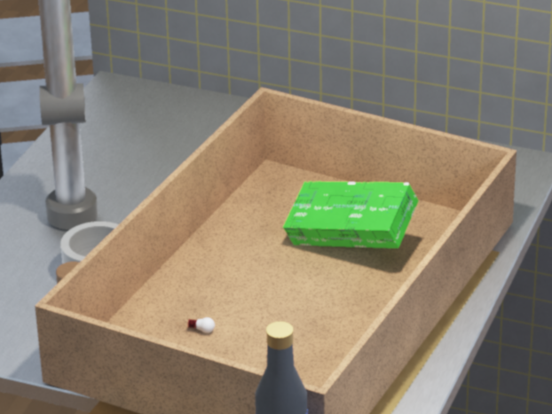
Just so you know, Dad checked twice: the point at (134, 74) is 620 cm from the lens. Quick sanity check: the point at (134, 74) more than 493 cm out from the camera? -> yes
